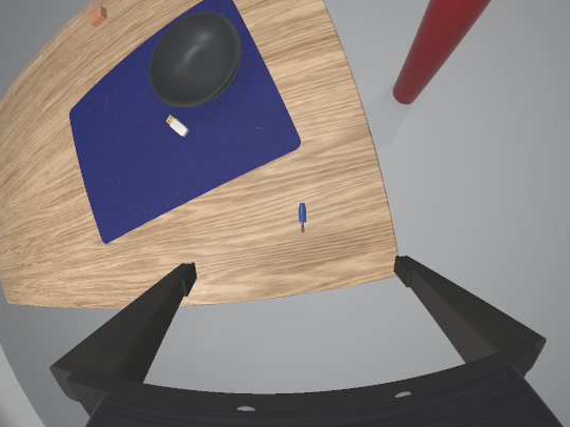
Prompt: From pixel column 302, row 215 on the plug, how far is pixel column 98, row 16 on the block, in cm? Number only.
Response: 55.6

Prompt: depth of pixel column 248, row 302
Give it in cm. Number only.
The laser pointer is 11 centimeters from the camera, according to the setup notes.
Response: 113.4

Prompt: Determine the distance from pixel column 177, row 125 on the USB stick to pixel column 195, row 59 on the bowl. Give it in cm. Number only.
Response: 10.5

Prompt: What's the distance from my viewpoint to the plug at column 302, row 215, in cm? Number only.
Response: 35.4

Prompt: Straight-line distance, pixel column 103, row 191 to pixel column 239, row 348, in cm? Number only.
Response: 99.1

